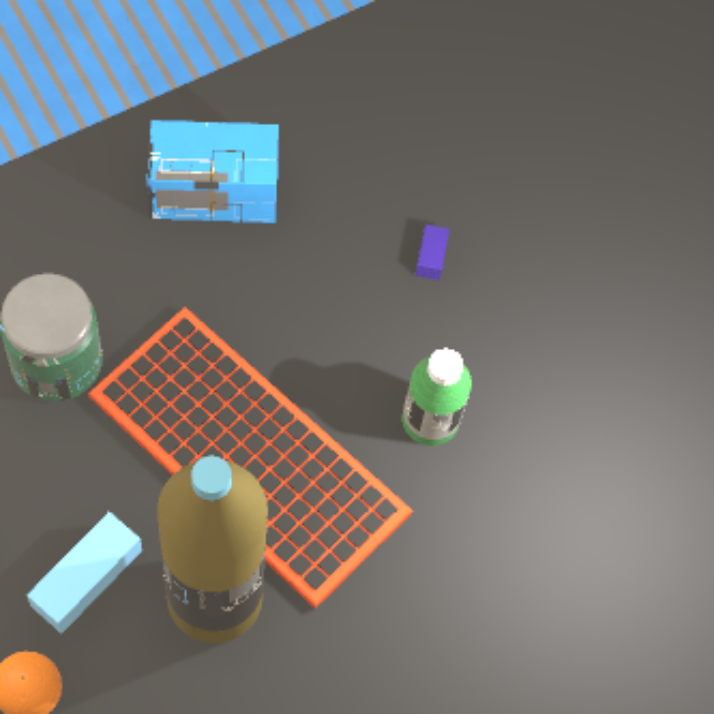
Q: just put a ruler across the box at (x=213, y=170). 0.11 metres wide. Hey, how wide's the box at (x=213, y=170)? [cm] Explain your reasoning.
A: True size = 11.0 cm (your figure)
So the width is 11.0 cm.
